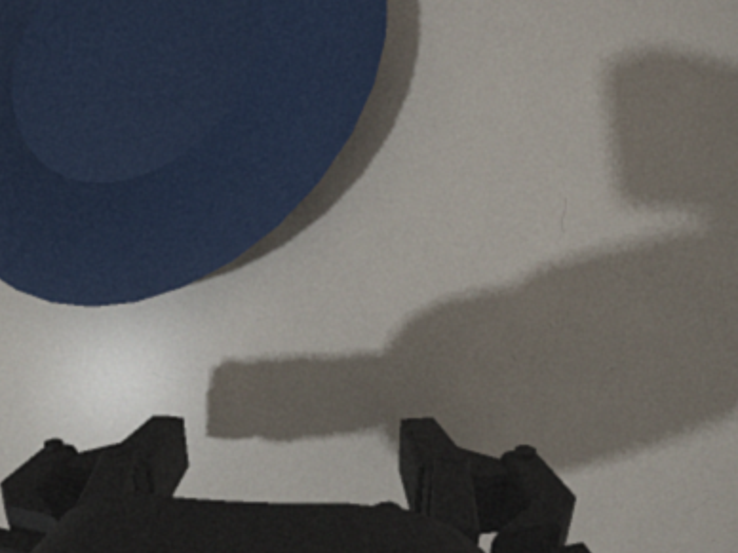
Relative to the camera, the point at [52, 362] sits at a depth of 5 inches.
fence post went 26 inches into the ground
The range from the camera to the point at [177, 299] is 5 inches.
